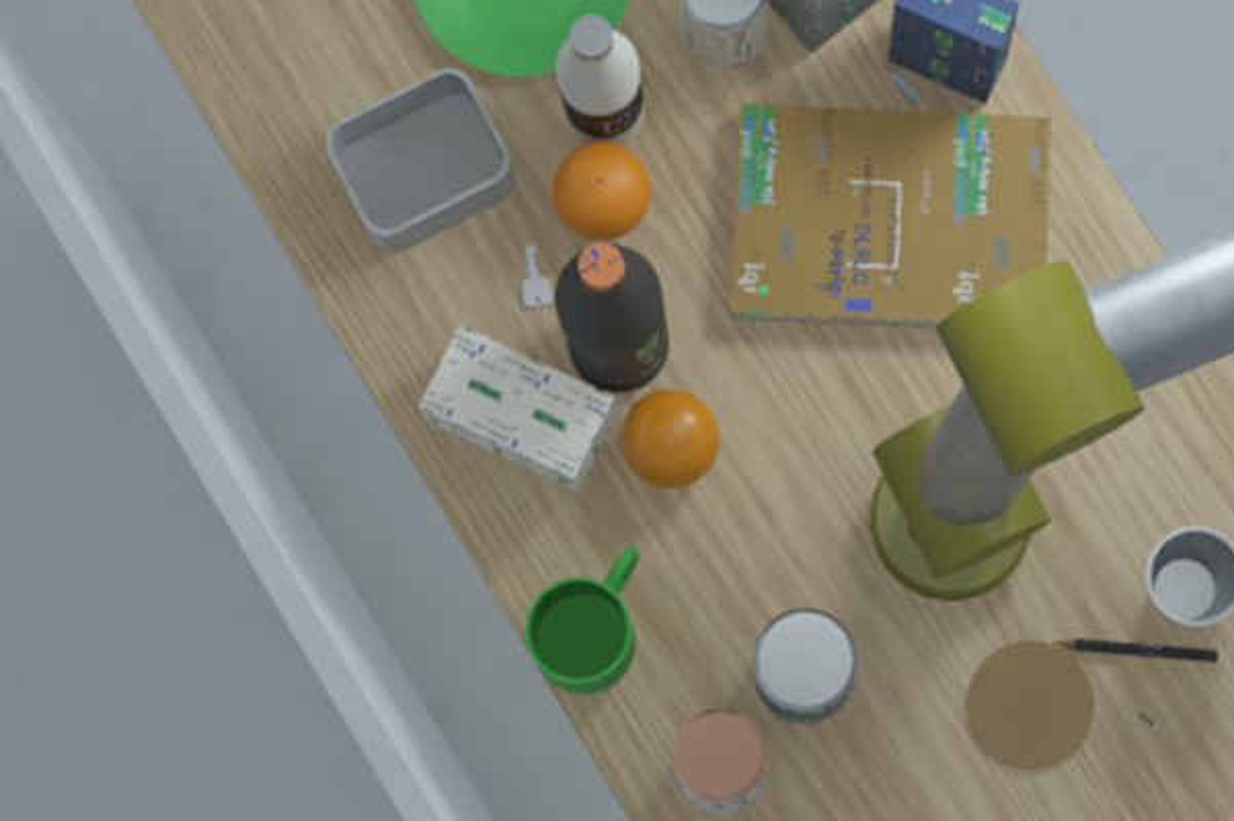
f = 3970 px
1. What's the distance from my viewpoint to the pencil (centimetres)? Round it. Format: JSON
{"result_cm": 291}
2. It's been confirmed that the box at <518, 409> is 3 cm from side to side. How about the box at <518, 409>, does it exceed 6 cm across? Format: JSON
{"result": false}
